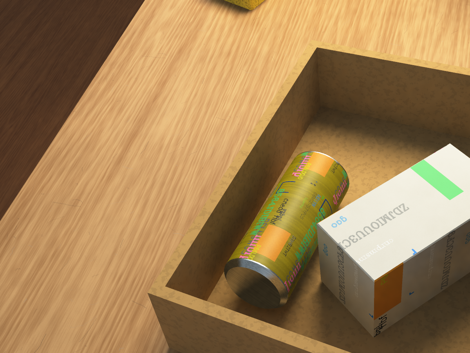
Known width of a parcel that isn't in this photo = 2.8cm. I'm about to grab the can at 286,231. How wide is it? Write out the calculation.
Distance from the camera: about 55.2 cm
Opposite edges: (260, 211), (316, 247)
Size in the image = sqrt((316 - 260)^2 + (247 - 211)^2) = 67 px
Focal length: about 710 px
Real size = distance from the camera * size in the image / focal length = 55.2 * 67 / 710 = 5.2 cm
